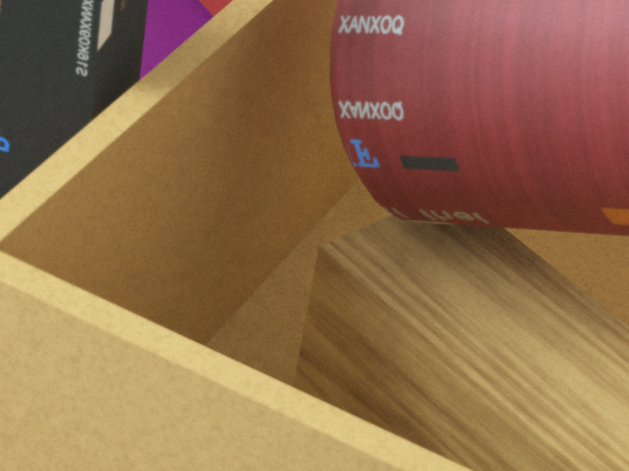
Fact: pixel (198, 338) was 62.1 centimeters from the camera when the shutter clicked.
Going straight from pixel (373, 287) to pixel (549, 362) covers 5 centimeters.
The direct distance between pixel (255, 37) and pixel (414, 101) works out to 6.4 centimeters.
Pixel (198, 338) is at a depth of 62.1 centimeters.
